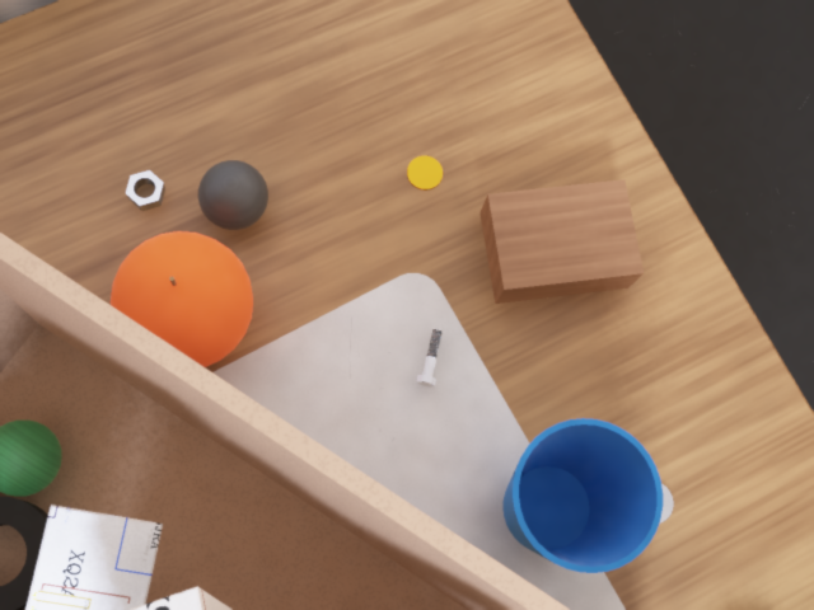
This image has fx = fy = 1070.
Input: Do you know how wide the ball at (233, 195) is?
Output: 3.8 centimetres
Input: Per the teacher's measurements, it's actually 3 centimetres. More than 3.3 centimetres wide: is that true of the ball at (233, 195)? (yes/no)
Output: no
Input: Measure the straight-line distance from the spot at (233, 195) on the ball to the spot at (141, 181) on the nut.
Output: 5.3 centimetres
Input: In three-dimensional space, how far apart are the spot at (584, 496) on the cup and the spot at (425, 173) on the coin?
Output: 16.6 centimetres
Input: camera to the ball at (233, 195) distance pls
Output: 46.5 centimetres
